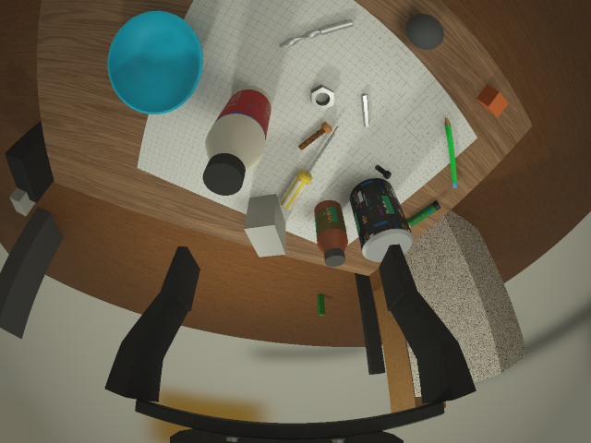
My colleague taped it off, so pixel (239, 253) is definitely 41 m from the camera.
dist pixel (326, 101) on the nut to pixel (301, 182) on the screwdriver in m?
0.117 m
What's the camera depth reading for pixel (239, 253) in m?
That 41 m doesn't fit this picture. I'd estimate 1.939 m.
